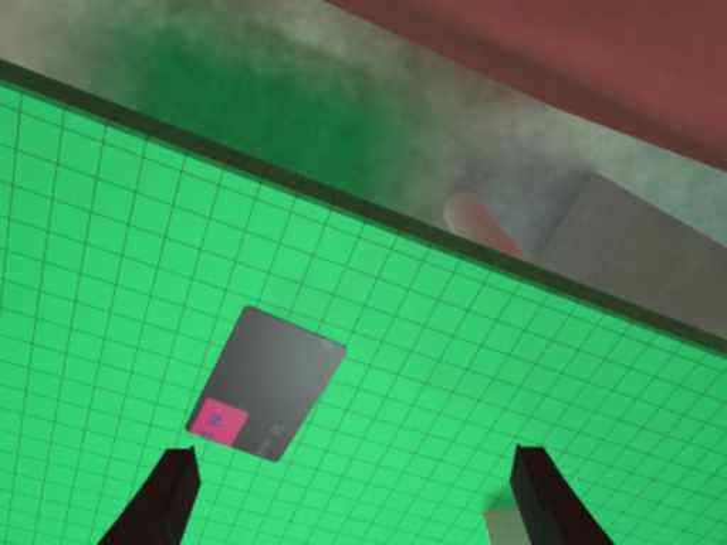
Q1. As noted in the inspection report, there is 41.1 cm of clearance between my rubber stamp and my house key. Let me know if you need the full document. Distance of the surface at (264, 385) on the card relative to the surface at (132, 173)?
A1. 11.6 cm.

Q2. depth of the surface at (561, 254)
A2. 109.2 cm.

